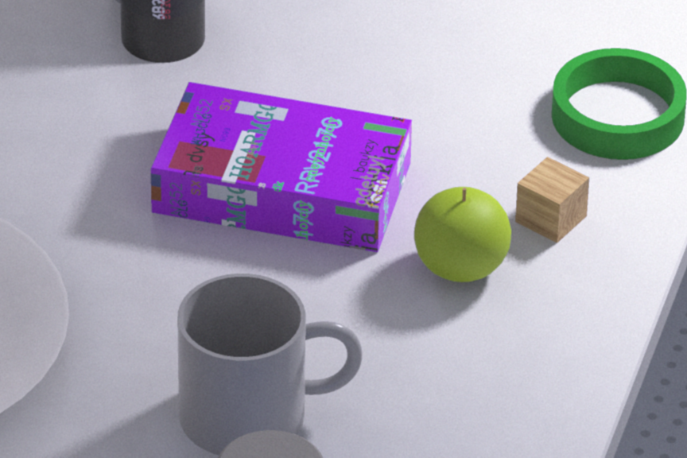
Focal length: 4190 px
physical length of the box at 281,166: 0.16 m
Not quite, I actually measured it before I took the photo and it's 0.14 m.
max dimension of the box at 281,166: 0.14 m
